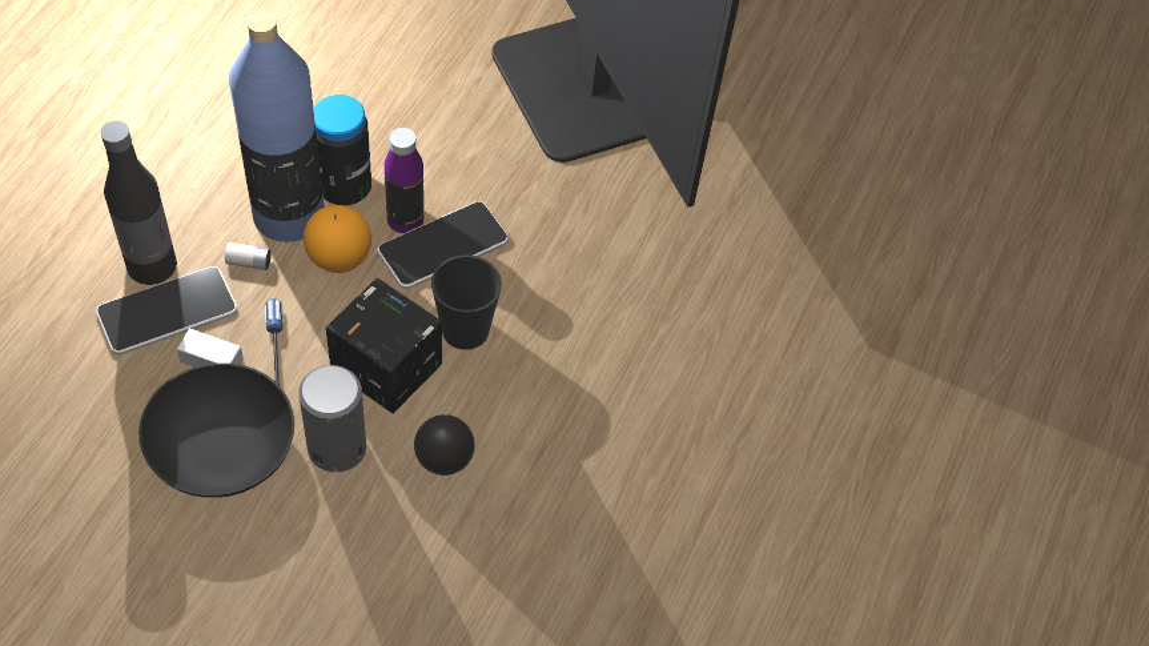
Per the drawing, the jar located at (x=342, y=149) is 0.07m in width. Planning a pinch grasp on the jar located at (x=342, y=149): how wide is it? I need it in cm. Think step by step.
Physical size = 7.0 cm (from the question)
So the width is 7.0 cm.
